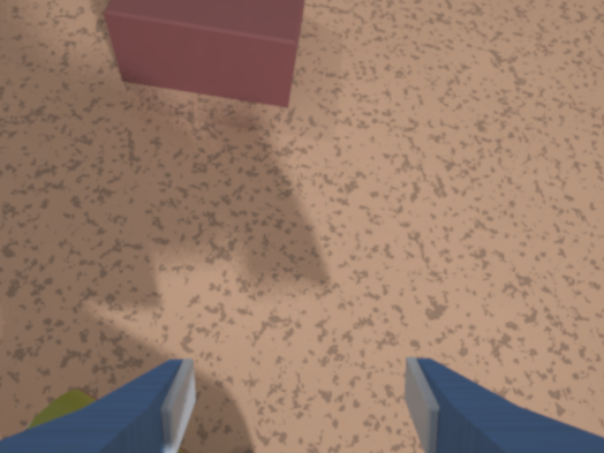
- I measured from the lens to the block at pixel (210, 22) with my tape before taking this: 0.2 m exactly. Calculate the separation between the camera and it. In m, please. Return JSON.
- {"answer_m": 0.2}
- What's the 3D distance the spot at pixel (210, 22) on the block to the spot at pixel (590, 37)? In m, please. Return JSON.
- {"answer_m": 0.216}
